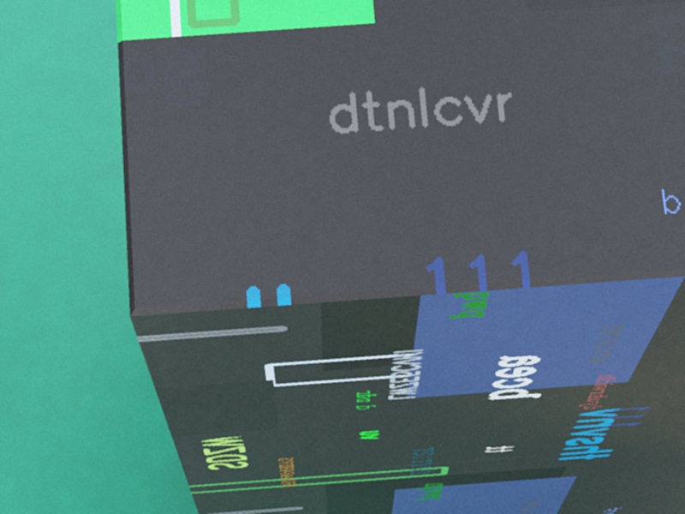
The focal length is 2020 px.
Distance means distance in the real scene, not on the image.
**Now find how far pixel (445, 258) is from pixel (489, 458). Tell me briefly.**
Looks like 0.112 m.

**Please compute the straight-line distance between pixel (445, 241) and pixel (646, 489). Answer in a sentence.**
My estimate is 0.162 m.

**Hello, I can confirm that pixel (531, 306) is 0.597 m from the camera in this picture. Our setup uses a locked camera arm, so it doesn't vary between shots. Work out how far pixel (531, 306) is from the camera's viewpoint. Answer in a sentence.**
The answer is 0.597 m.

